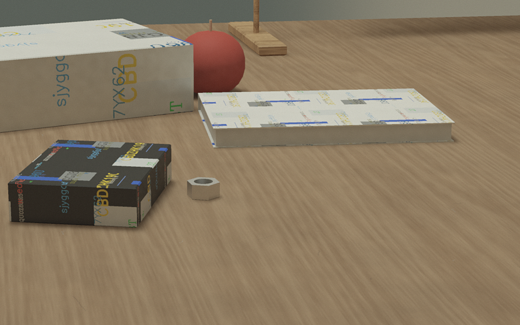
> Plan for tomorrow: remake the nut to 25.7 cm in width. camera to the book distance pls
Along the camera's viewing axis, the book is 101 cm out.
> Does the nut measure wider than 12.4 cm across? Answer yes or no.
No
